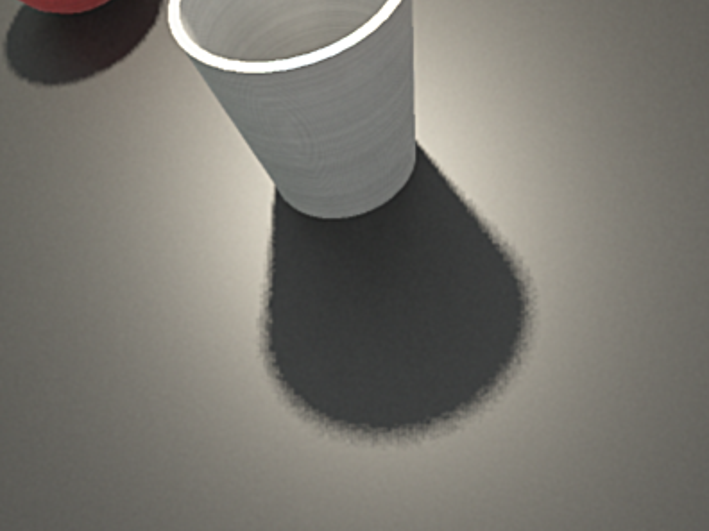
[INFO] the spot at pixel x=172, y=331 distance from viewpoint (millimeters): 310
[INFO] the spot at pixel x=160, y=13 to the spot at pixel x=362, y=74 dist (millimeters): 176
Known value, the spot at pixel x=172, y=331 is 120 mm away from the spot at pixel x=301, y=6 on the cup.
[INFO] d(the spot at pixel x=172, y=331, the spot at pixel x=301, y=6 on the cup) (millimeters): 120
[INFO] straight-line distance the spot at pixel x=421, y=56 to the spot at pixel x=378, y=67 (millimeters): 100
